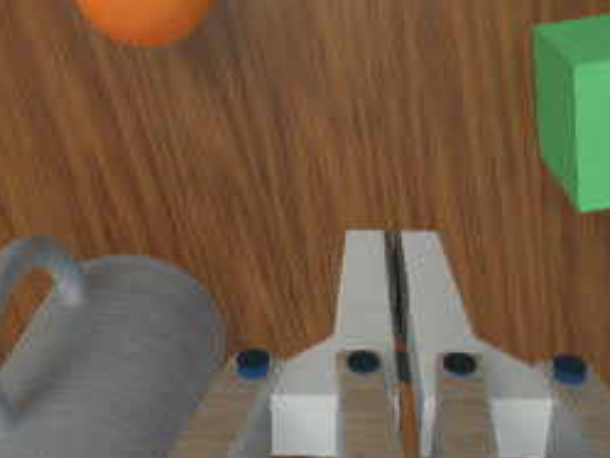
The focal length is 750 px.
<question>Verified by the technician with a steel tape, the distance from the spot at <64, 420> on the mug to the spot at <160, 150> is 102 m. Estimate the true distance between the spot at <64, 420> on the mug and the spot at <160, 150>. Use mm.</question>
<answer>About 102 mm, going by the photo. Is 102 m a typo?</answer>
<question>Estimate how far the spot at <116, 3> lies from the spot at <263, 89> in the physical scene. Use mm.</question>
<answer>69 mm.</answer>
